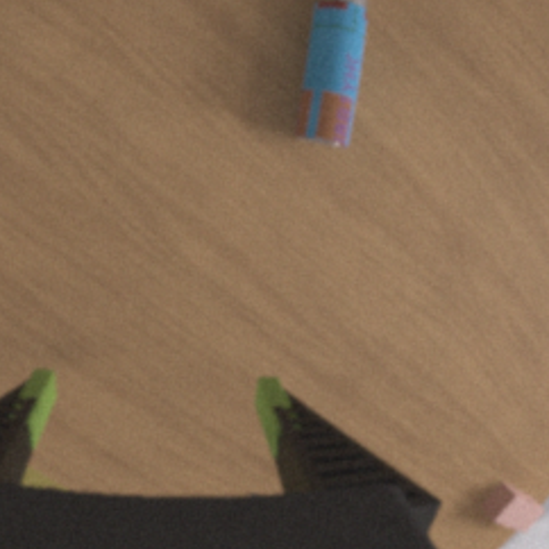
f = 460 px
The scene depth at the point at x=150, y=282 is 18 centimetres.
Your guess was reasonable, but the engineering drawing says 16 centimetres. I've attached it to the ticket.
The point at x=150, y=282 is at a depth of 16 centimetres.
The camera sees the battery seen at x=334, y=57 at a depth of 14 centimetres.
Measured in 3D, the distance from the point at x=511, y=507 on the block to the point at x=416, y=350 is 14 centimetres.
